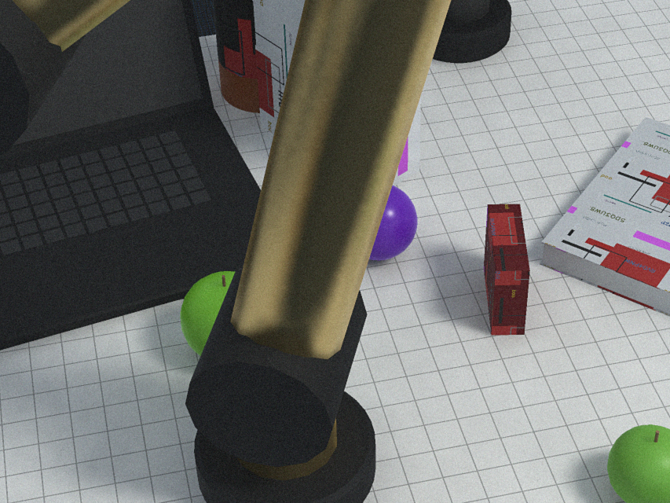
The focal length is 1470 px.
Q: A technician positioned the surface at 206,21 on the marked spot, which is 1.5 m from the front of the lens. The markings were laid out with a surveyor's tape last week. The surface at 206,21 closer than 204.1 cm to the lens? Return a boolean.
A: true
